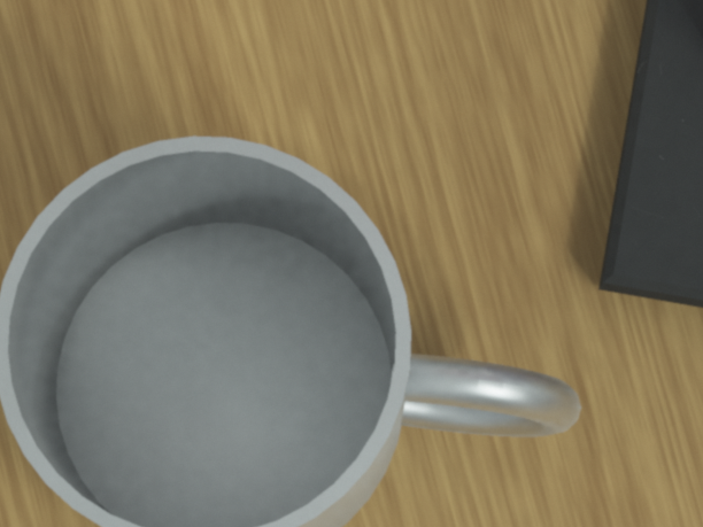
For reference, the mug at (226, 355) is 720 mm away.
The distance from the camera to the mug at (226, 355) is 720 mm.
